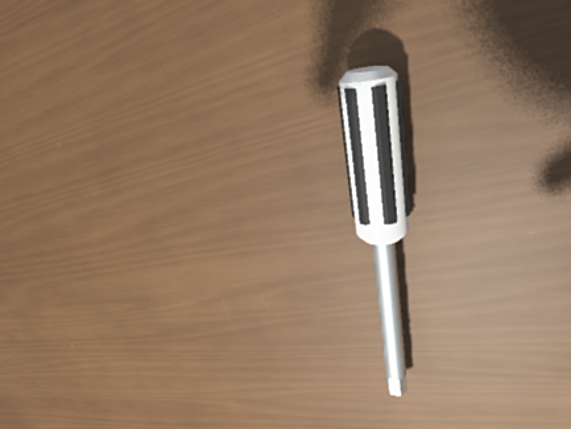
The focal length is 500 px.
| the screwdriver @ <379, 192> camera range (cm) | 19 |
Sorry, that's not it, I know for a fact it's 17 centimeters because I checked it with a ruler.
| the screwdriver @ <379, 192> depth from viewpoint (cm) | 17 |
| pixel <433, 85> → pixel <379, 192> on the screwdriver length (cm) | 4 |
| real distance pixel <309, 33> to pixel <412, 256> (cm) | 9 |
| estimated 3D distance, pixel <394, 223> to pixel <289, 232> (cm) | 6 |
